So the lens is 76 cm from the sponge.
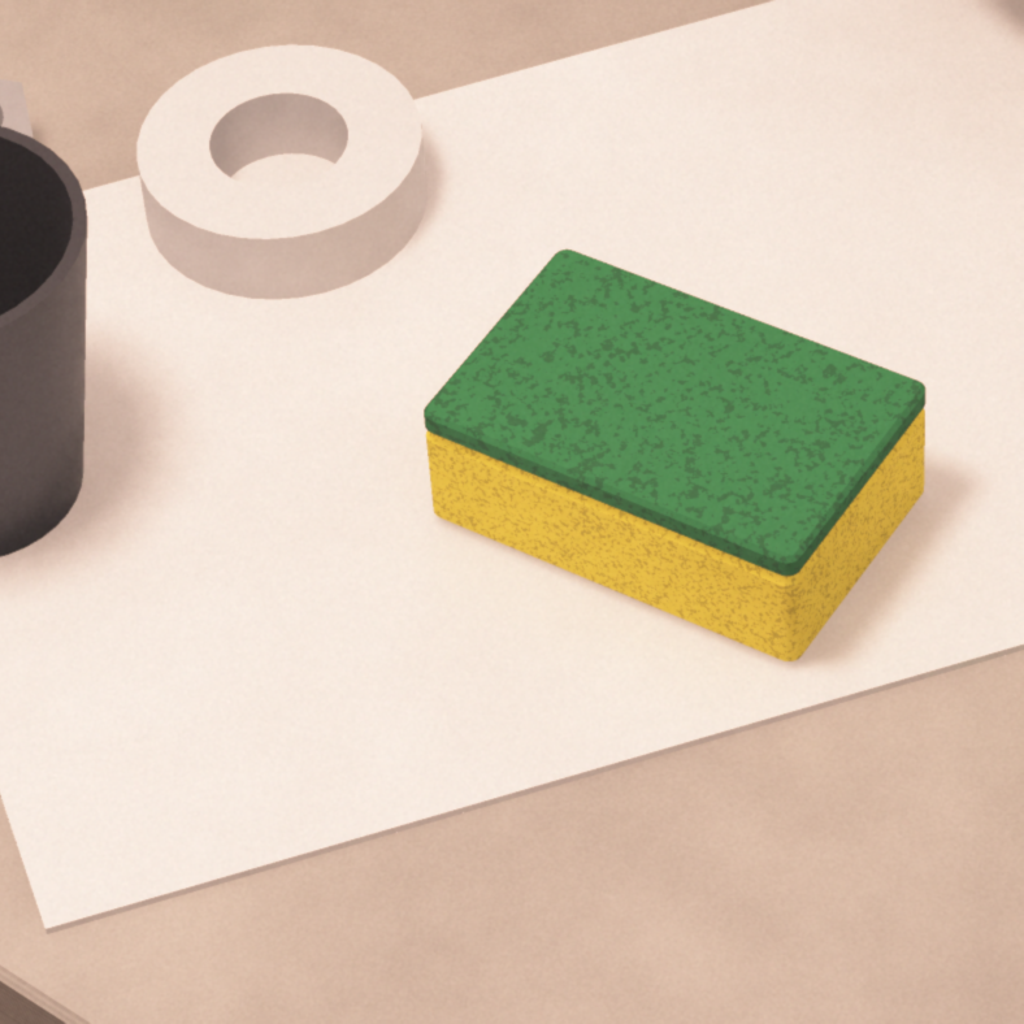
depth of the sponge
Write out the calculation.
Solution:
Distance = 76.0 cm (your figure)
Answer: 76.0 cm
